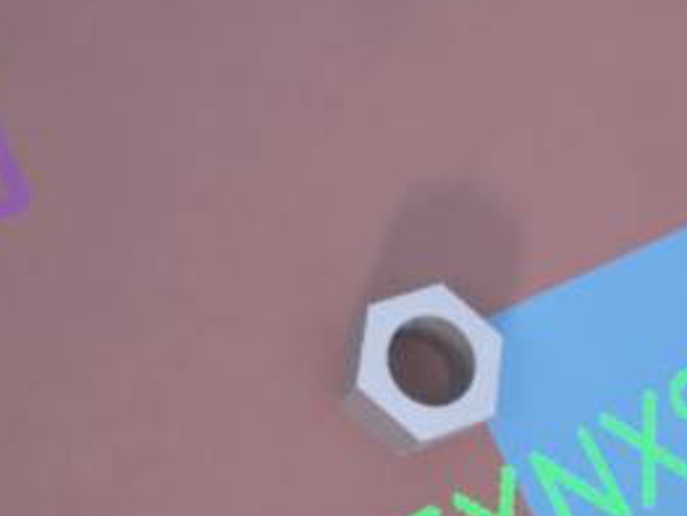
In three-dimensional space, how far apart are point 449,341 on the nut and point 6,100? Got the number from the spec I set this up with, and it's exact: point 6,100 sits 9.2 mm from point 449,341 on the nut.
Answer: That 9.2 mm doesn't fit this picture. I'd estimate 9.2 centimeters.
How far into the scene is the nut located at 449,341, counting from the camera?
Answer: 22.7 centimeters
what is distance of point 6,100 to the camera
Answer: 22.8 centimeters
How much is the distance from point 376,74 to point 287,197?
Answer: 3.5 centimeters
